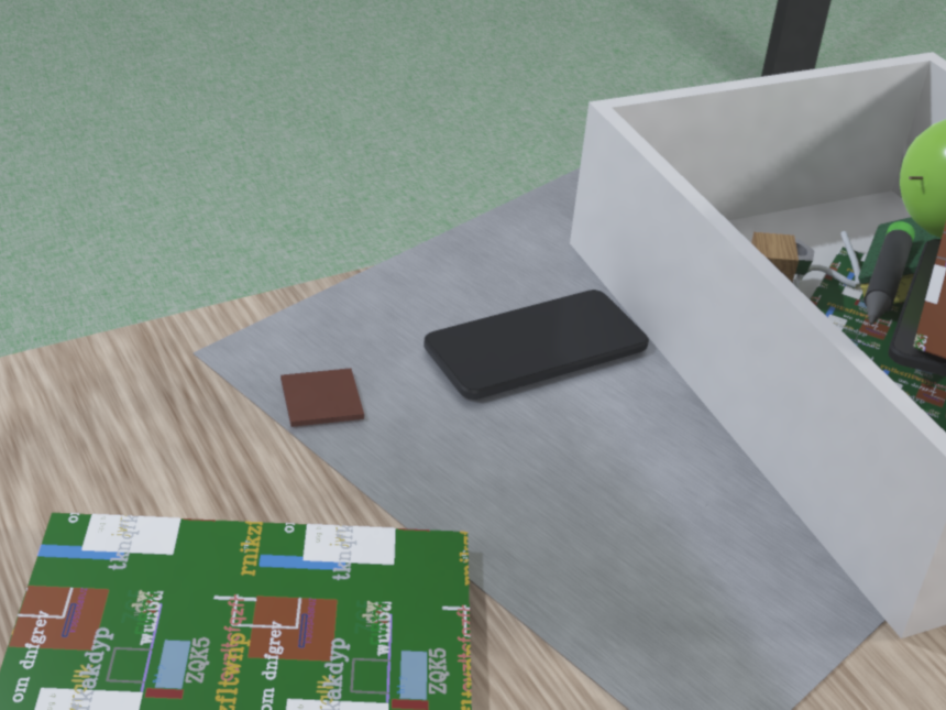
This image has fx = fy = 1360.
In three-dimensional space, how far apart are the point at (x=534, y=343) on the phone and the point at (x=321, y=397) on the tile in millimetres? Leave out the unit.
151
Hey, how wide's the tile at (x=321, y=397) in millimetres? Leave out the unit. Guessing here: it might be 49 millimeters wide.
46
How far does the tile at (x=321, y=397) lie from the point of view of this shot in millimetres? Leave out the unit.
862
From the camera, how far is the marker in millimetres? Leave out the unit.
902
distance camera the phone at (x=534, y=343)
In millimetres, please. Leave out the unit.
911
